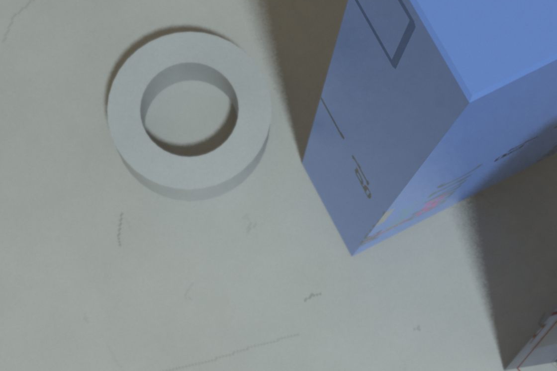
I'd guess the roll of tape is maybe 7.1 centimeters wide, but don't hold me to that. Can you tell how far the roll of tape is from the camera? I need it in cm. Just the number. 34.5
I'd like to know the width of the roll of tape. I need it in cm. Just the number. 5.3
